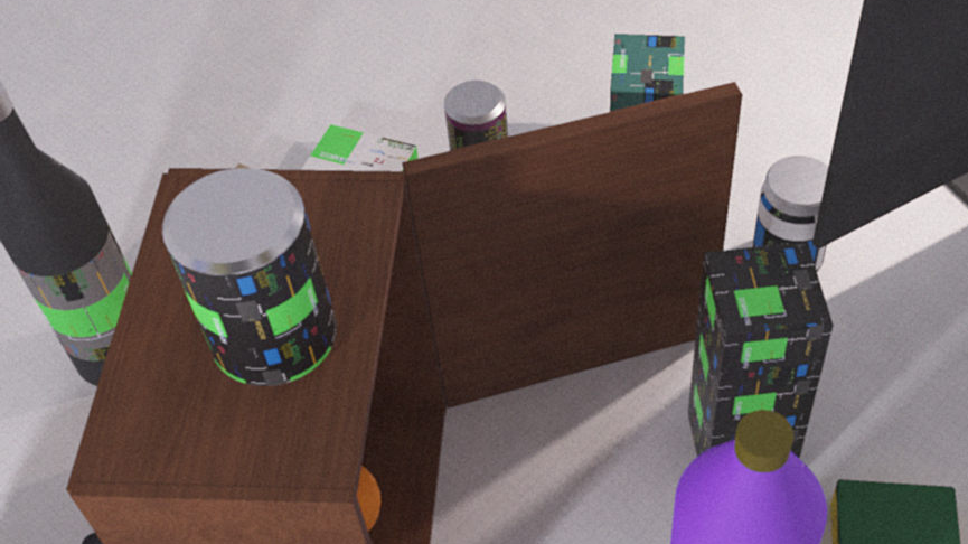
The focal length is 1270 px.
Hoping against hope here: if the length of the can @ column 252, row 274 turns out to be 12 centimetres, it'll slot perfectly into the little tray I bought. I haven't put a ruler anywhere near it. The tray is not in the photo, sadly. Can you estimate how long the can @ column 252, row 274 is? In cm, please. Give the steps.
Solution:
Depth ≈ 70.2 cm
Endpoints: (213, 174), (300, 378)
Size in pixels = √((300 − 213)² + (378 − 174)²) = 222 px
Actual size = depth × size in pixels ÷ focal length = 70.2 × 222 ÷ 1270 = 12.3 cm
